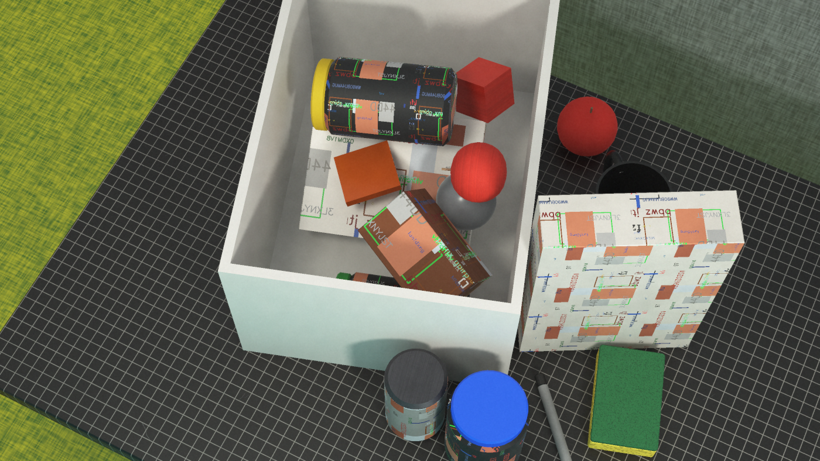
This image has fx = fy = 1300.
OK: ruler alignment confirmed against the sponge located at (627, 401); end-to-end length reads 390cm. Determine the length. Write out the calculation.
390cm can't be right, so I'll go by the picture.
Depth ~ 142.8 cm
Endpoints: (622, 452), (632, 349)
Size in pixels = sqrt((632 - 622)**2 + (452 - 349)**2) = 103 px
Actual size = depth * size in pixels / focal length = 142.8 * 103 / 1300 = 11.3 cm
